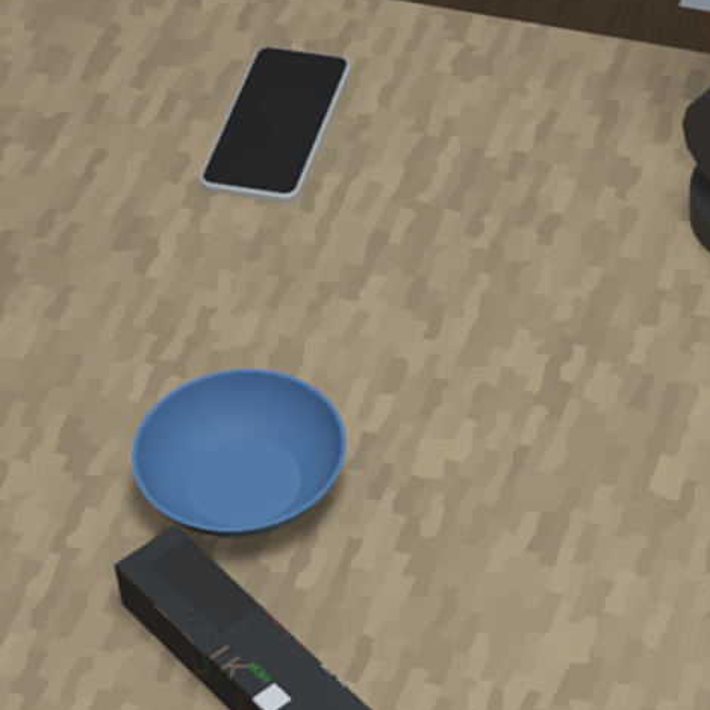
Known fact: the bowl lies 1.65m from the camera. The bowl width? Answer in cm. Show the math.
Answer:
Distance = 165.0 cm (your figure)
Edges: (132, 453), (344, 453)
Size in pixels = 344 - 132 = 212 px
Focal length ≈ 3040 px
Actual size = distance · size in pixels / focal length = 165.0 · 212 / 3040 = 11.5 cm
